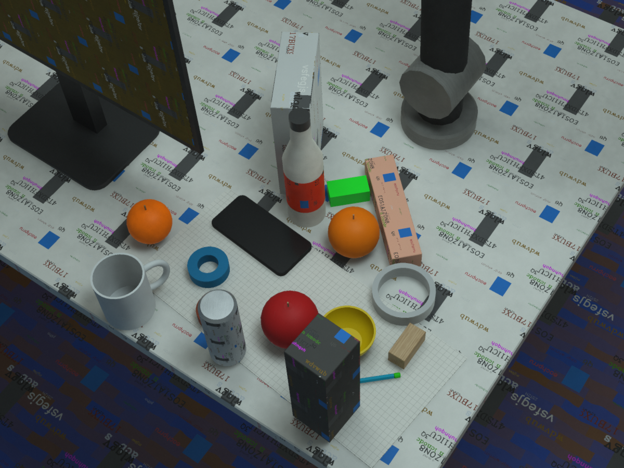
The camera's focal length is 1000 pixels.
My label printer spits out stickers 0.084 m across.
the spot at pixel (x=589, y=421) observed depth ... 2.24 m.
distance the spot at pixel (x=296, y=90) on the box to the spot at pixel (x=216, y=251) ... 0.27 m.
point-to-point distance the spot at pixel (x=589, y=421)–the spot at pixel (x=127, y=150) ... 1.24 m.
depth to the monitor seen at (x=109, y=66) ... 1.43 m.
